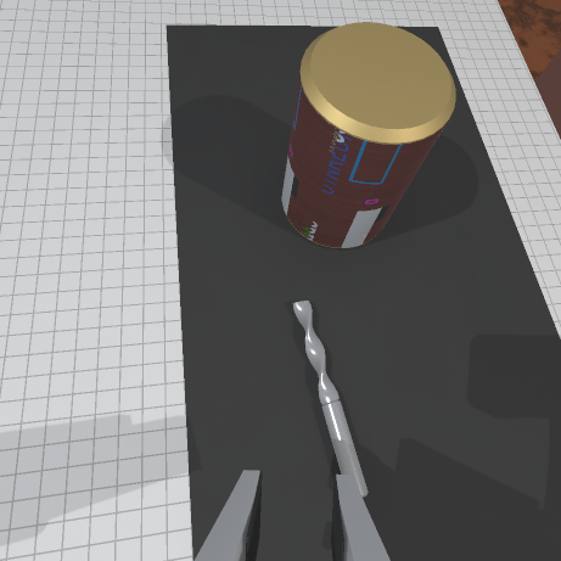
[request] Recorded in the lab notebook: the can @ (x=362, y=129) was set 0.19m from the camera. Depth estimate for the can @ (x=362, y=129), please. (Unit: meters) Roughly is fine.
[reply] 0.19m
